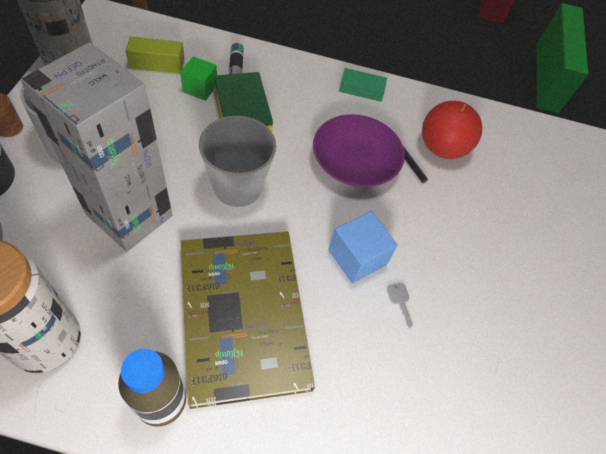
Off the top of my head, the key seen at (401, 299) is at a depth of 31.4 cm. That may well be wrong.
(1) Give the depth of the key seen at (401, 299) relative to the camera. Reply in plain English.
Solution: The camera is 54.3 cm from the key seen at (401, 299).
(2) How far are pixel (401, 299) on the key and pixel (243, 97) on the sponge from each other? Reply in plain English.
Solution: Approximately 31.9 cm.
